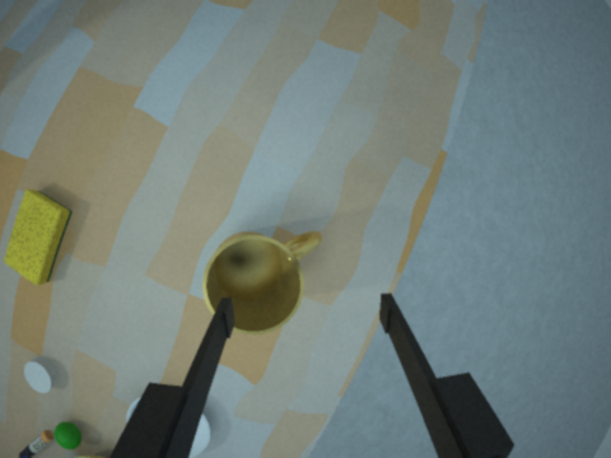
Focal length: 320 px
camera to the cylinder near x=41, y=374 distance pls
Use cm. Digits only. 27.4
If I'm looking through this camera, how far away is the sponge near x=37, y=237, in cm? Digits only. 26.9
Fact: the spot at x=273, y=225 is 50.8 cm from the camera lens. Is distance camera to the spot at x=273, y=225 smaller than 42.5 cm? No.
